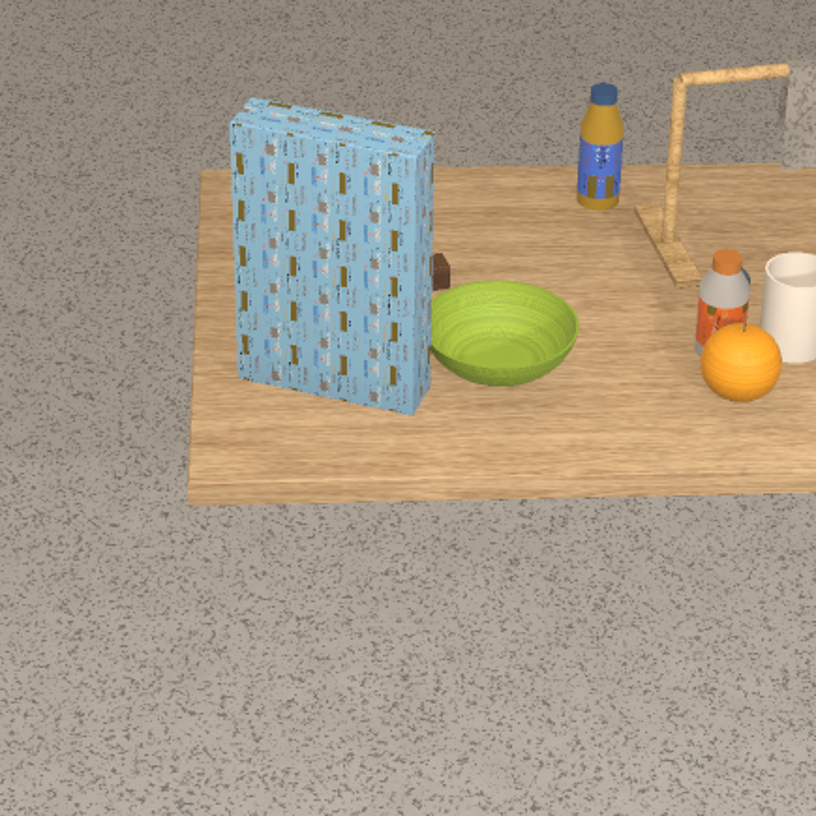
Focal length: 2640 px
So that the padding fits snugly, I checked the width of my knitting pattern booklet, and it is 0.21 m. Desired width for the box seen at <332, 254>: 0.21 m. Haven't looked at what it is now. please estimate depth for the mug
2.69 m.

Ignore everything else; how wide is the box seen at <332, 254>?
0.2 m.

